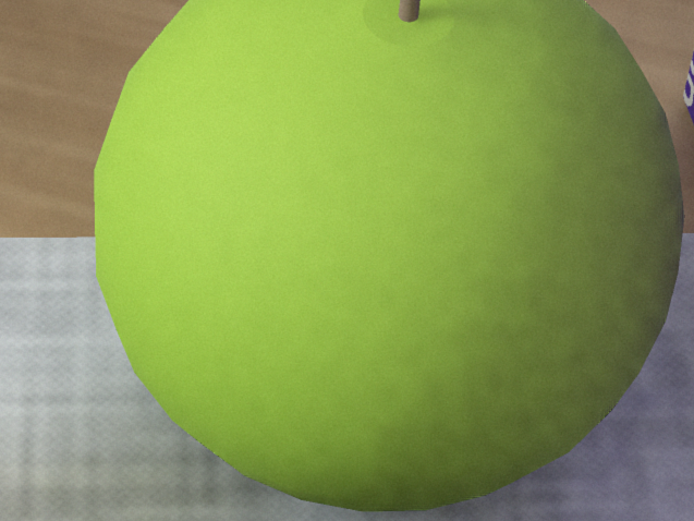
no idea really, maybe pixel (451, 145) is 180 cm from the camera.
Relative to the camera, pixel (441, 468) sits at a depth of 29.1 cm.
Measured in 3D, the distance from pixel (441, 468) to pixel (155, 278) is 4.3 cm.
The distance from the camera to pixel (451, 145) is 27.7 cm.
